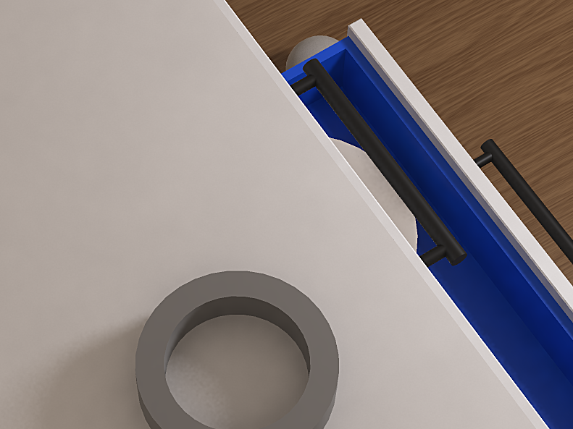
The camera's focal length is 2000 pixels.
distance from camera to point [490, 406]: 1055 millimetres
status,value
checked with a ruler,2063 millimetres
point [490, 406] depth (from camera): 2063 millimetres
